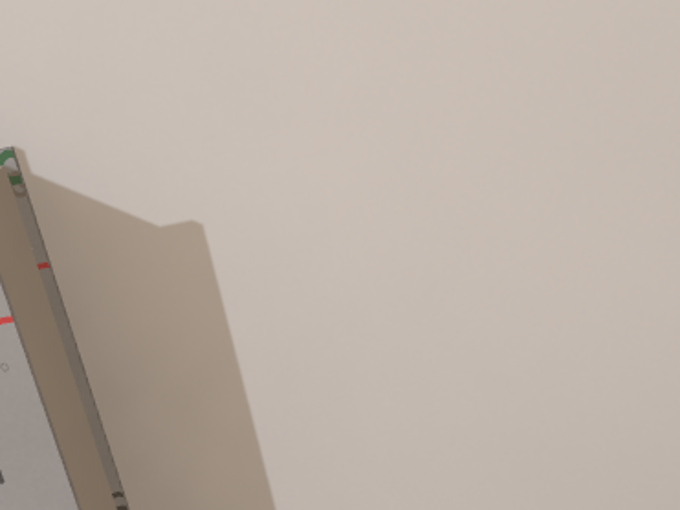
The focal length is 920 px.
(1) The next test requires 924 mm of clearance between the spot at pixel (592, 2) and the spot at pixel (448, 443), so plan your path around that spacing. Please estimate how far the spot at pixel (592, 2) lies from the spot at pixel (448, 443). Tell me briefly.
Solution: Roughly 62 mm in a straight line.
